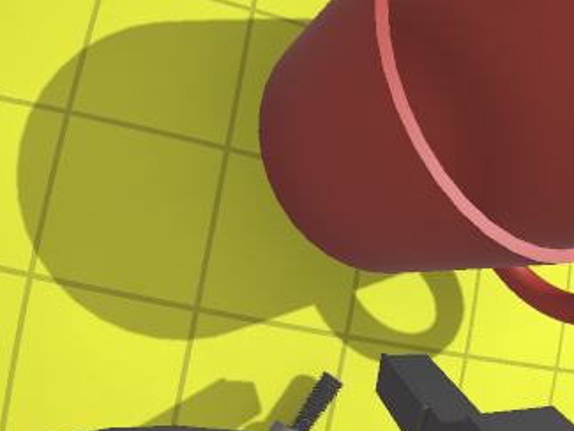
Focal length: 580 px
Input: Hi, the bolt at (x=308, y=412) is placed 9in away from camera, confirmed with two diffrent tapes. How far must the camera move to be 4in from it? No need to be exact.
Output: 5in
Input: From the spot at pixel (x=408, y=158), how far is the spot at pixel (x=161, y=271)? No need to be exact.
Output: 5in
